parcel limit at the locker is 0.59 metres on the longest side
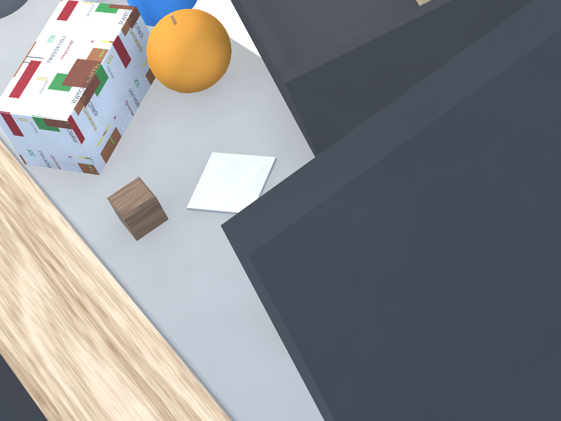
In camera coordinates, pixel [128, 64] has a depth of 1.49 metres.
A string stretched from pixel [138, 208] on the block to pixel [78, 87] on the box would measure 0.12 metres.
